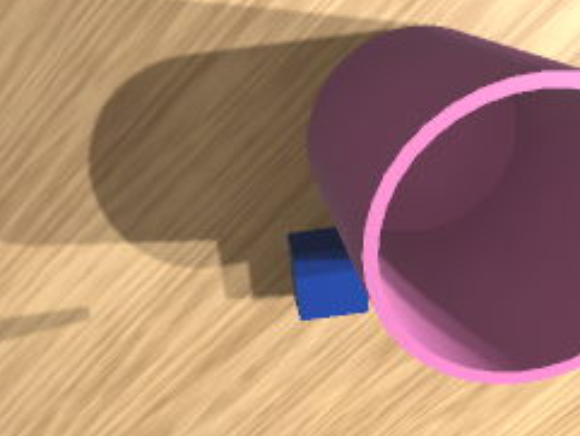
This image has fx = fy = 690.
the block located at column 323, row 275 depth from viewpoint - 8 in
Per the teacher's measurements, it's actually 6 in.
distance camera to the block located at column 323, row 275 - 6 in
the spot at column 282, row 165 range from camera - 6 in
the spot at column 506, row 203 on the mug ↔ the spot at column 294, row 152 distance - 2 in
